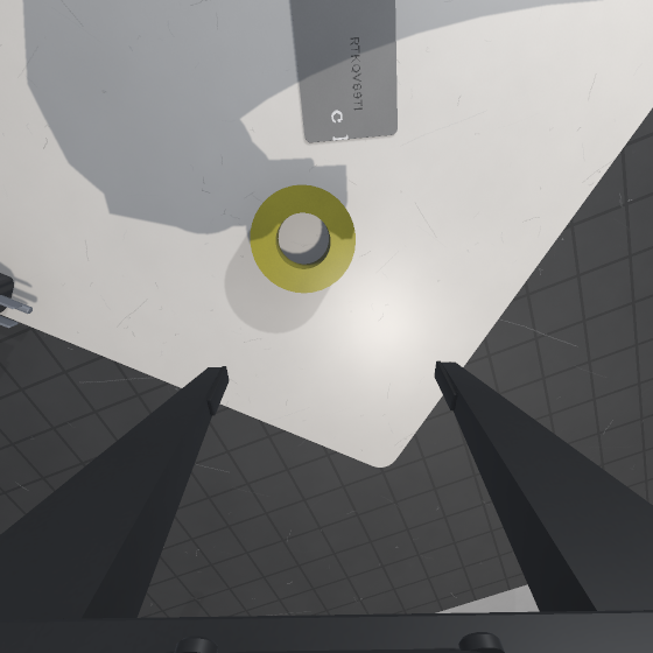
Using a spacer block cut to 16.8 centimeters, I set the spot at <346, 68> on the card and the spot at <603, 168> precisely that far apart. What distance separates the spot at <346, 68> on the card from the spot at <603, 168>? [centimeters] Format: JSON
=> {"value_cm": 16.8}
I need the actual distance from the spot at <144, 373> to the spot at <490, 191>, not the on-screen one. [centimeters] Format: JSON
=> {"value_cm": 26.2}
